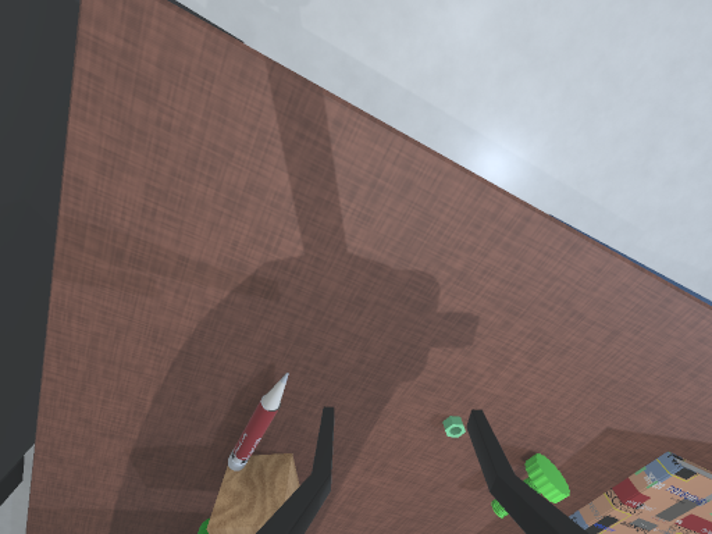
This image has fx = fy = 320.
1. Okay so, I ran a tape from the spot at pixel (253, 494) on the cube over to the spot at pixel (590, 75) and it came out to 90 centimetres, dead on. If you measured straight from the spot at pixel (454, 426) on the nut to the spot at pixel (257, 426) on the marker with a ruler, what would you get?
Approximately 10 centimetres.
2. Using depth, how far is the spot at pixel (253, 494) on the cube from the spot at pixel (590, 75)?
90 centimetres.
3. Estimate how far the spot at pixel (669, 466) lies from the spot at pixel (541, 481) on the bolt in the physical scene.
Approximately 8.3 centimetres.
